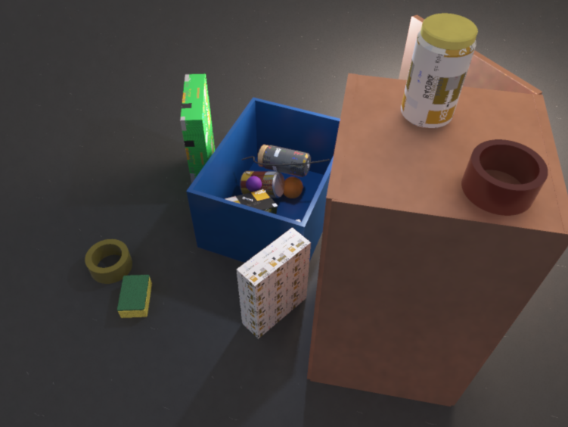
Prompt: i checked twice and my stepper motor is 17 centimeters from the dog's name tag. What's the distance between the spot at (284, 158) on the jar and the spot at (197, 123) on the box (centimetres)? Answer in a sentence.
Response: They're about 26.2 centimeters apart.

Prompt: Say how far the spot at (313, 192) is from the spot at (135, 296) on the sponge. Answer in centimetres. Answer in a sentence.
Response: It comes to 59.3 centimeters.

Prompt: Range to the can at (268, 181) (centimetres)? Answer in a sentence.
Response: The camera is 140 centimeters from the can at (268, 181).

